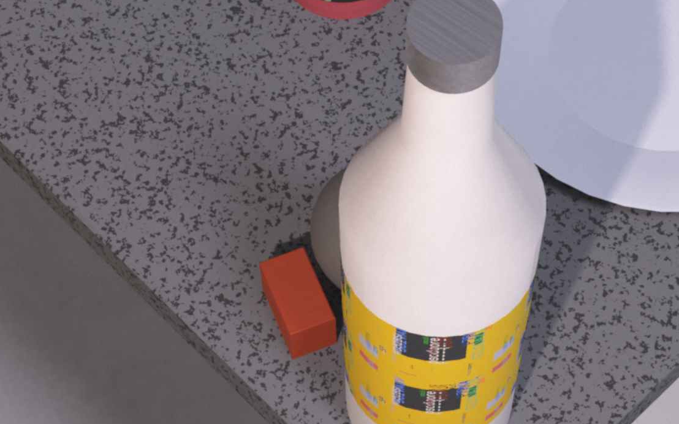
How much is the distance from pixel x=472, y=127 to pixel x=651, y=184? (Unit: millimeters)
It's about 290 mm.

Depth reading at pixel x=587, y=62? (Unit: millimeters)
The camera is 899 mm from pixel x=587, y=62.

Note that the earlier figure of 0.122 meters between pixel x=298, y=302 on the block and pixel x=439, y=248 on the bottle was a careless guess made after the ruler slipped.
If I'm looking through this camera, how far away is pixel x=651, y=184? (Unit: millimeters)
I'd estimate 854 mm.

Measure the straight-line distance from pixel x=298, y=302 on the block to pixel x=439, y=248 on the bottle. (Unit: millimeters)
The distance is about 197 mm.

